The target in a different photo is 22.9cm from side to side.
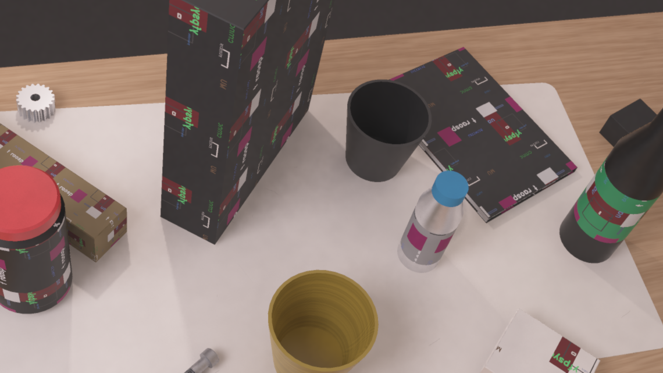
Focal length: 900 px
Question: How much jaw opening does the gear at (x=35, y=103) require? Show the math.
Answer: Distance from the camera ≈ 87.1 cm
Opposite edges: (17, 103), (54, 103)
Apparent size = 54 - 17 = 37 px
Physical size = distance from the camera * apparent size / focal length = 87.1 * 37 / 900 = 3.6 cm
